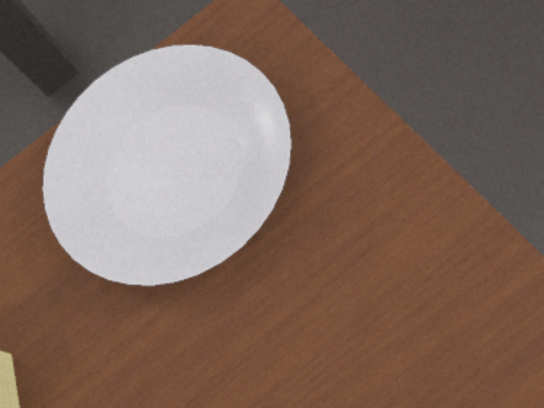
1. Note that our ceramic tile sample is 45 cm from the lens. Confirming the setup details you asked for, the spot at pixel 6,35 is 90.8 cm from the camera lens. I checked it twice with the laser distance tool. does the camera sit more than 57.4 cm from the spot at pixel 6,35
Yep
